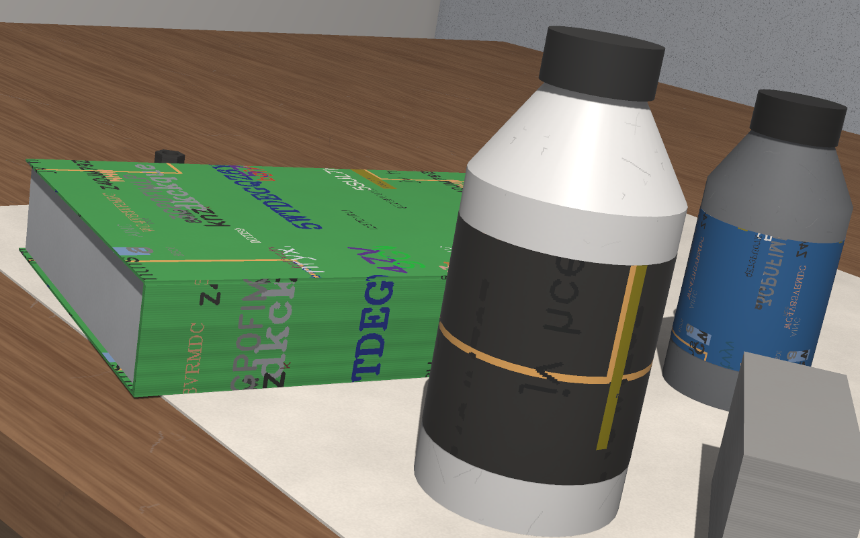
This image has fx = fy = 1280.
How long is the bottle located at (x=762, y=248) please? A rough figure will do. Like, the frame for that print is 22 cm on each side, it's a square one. 11 cm.
